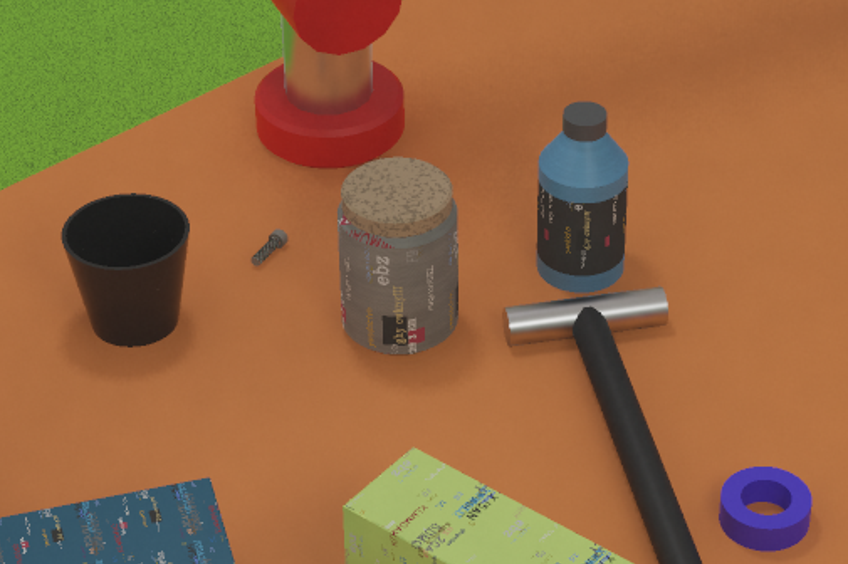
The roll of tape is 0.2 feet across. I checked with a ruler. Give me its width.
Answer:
0.2 feet
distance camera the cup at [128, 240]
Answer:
6.2 feet
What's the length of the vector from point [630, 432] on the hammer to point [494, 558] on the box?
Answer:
0.8 feet
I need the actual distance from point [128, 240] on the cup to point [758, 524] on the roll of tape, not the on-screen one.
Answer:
1.8 feet
